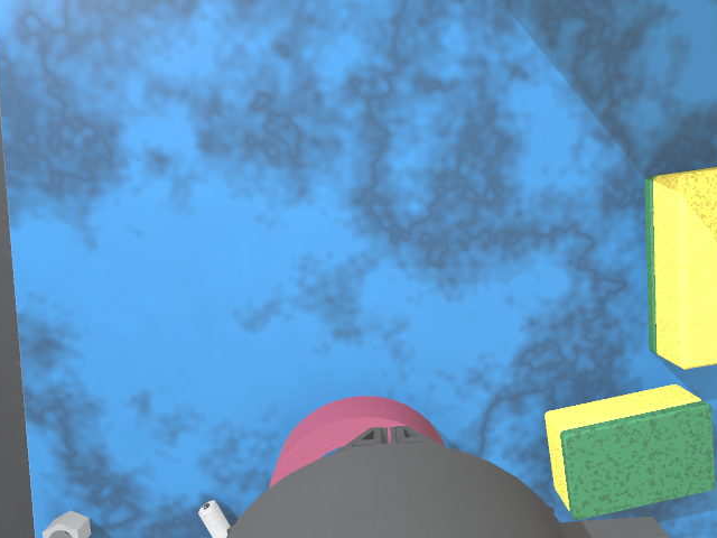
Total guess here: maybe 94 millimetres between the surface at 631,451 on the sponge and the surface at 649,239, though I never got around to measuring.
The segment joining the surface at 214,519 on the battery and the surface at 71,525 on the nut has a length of 81 millimetres.
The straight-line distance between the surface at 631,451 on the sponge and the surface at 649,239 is 120 millimetres.
